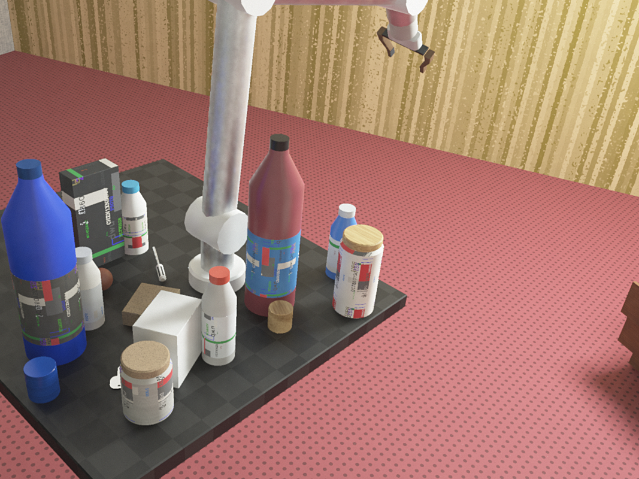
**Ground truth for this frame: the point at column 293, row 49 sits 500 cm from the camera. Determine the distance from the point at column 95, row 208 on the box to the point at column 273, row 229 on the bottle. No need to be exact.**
44 cm

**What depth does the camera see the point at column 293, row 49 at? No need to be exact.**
500 cm

